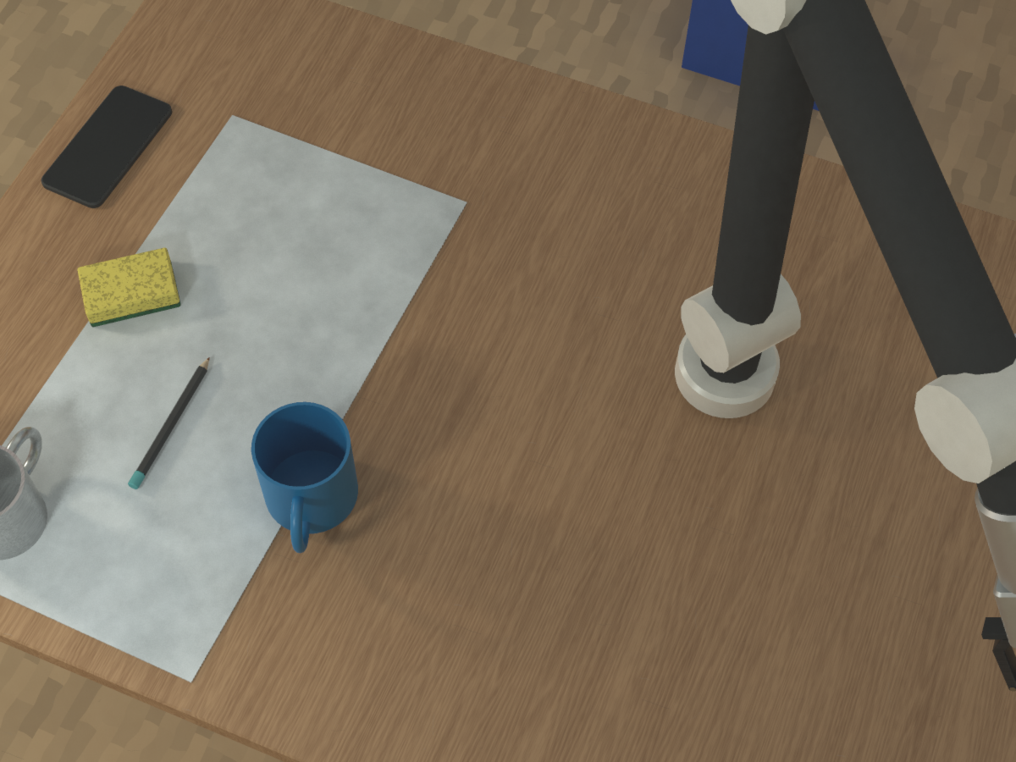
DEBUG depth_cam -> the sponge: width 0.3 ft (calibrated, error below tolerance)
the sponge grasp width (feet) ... 0.3
